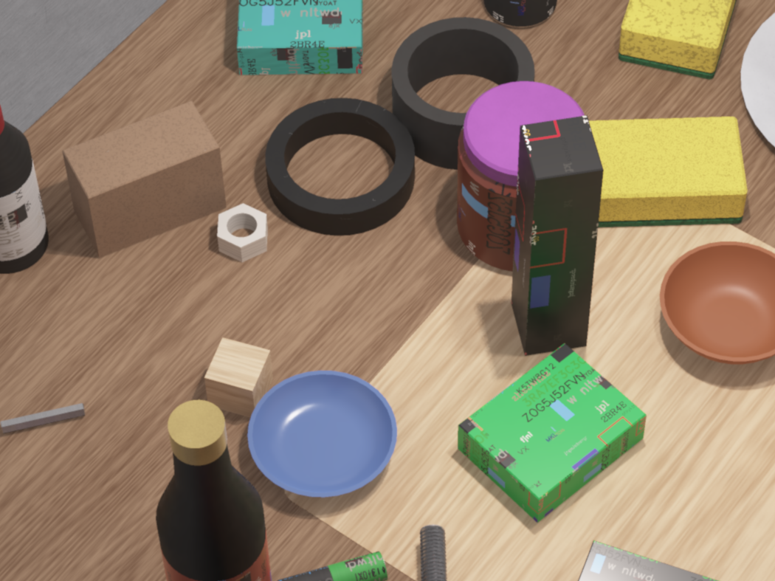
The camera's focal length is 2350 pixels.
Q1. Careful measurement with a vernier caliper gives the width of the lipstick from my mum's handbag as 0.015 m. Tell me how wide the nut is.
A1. That'd be about 0.03 m.

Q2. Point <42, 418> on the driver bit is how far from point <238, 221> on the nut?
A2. They're about 0.2 m apart.

